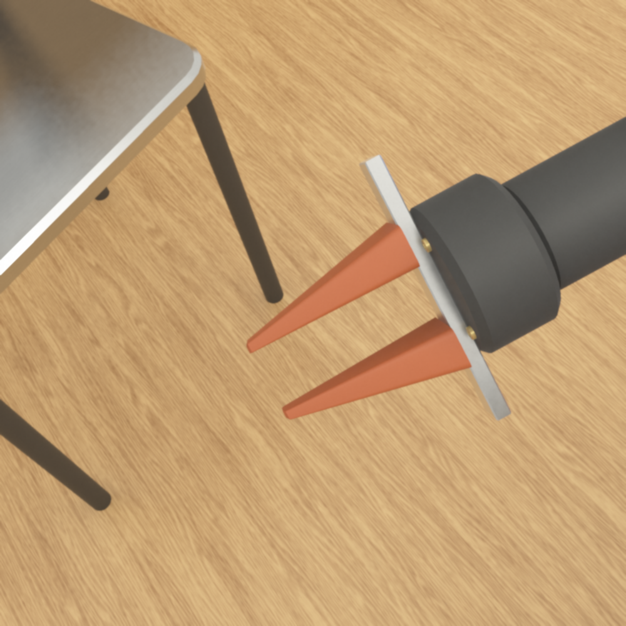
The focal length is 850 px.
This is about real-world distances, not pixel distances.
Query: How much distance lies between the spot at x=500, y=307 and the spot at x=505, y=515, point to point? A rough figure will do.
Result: 33 inches.
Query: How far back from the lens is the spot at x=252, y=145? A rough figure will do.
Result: 56 inches.
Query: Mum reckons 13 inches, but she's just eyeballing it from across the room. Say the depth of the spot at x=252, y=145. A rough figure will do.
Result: 56 inches.
